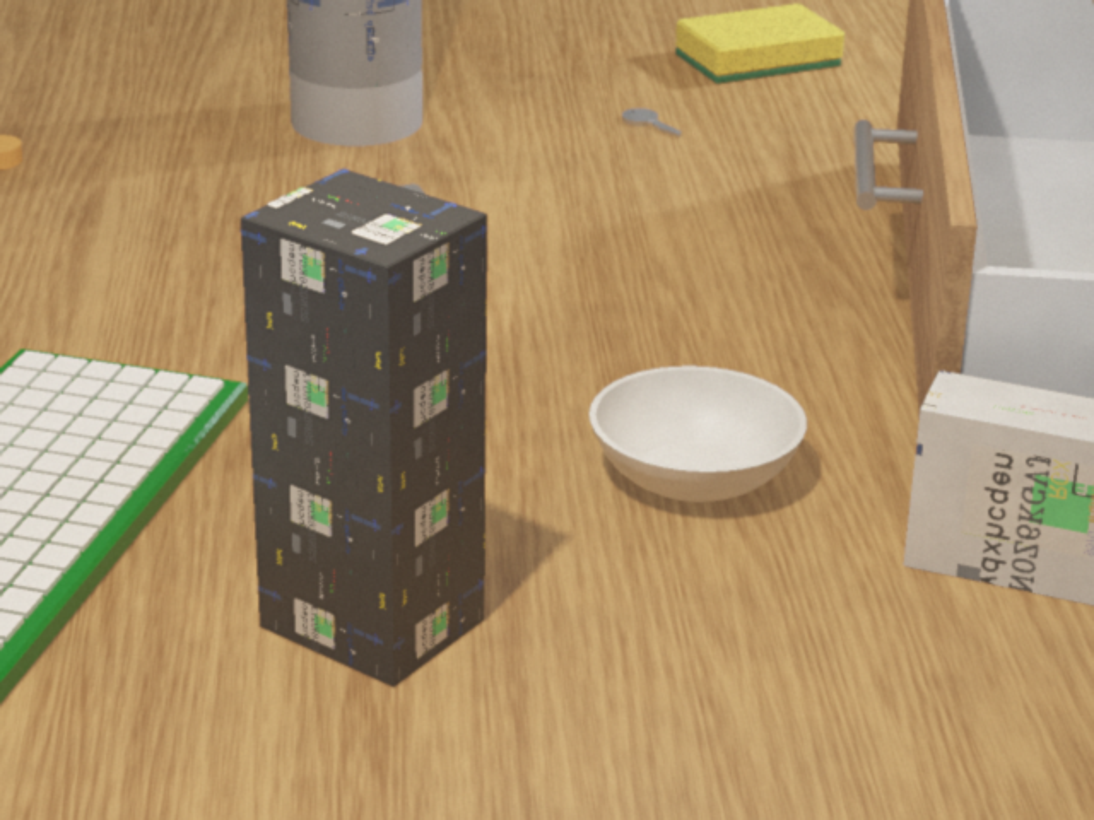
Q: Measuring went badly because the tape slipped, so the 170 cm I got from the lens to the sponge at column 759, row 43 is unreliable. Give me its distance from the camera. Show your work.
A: Actual size ≈ 11.9 cm
Endpoints: (677, 54), (843, 32)
Size in the image = √((843 - 677)² + (54 - 32)²) = 167 px
Focal length ≈ 2340 px
Depth = focal length · actual size / size in the image = 2340 · 11.9 / 167 = 166.7 cm
